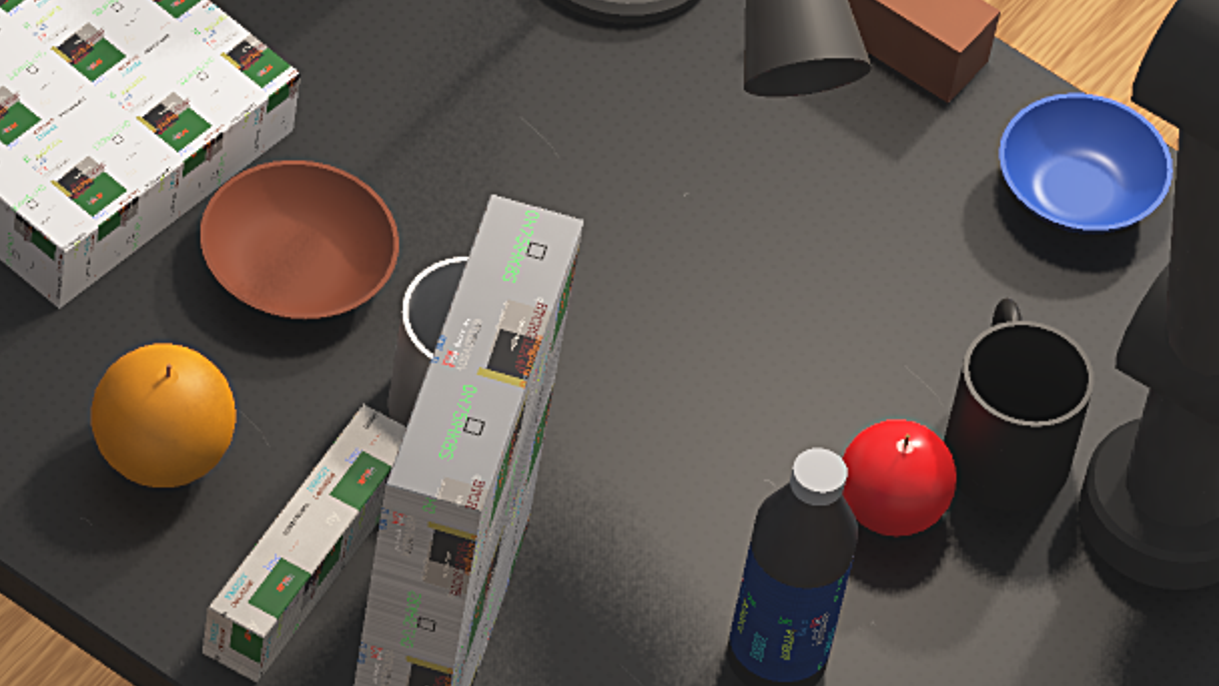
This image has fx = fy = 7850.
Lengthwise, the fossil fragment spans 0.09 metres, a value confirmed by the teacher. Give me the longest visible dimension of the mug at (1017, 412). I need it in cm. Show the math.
Distance from the camera ~ 455.2 cm
Endpoints: (992, 505), (1042, 323)
Span in the image = sqrt((1042 - 992)**2 + (505 - 323)**2) = 189 px
True span = distance from the camera * span in the image / focal length = 455.2 * 189 / 7850 = 11.0 cm
